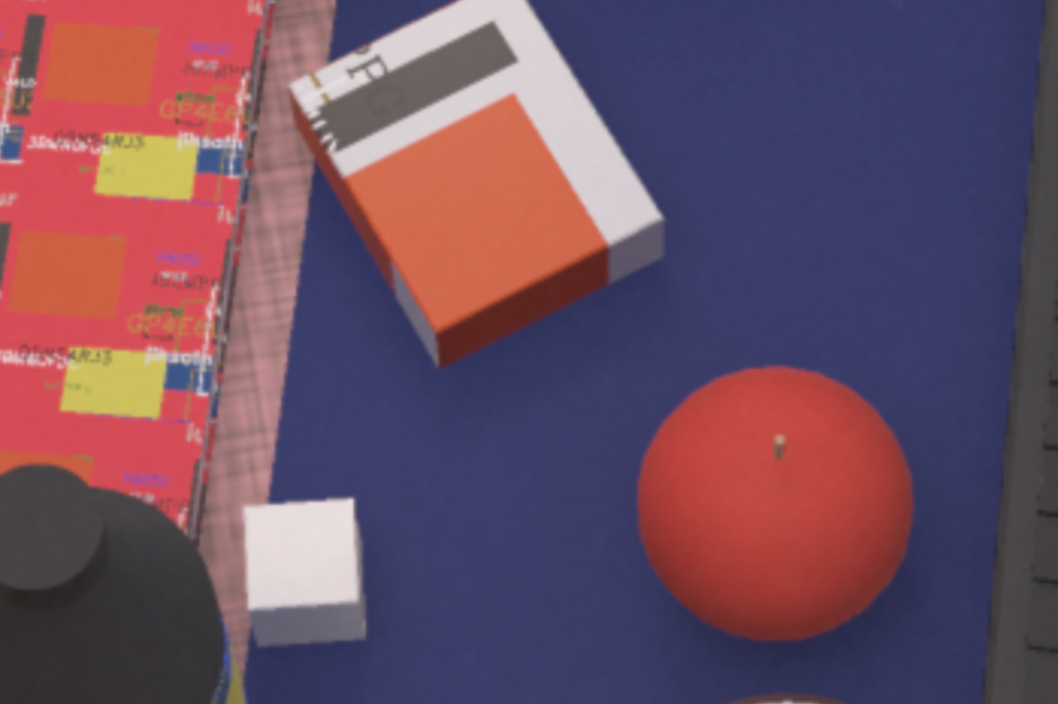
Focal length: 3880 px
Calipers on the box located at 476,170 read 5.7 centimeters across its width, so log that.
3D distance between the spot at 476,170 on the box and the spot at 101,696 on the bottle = 19.4 centimeters
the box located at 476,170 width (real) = 5.7 centimeters
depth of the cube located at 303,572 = 80.3 centimeters
